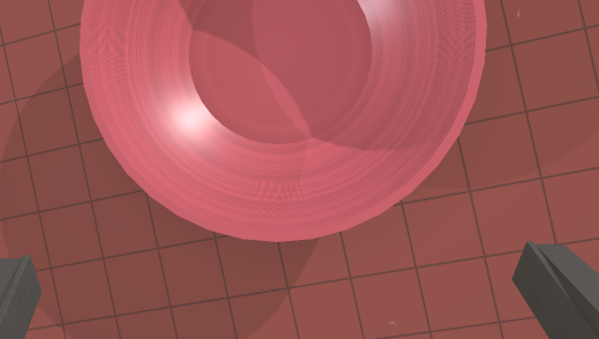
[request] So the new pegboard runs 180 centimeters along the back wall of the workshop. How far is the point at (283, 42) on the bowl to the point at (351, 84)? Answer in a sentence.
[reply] They're about 3.1 centimeters apart.
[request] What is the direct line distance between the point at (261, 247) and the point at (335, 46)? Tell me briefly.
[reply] Estimated: 8.4 centimeters.
